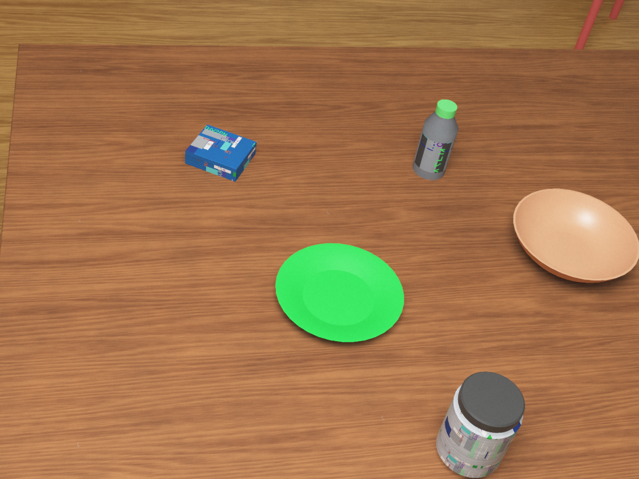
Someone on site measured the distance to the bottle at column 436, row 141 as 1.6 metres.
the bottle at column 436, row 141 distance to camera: 1.6 metres
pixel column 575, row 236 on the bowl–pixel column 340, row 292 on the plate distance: 0.481 metres
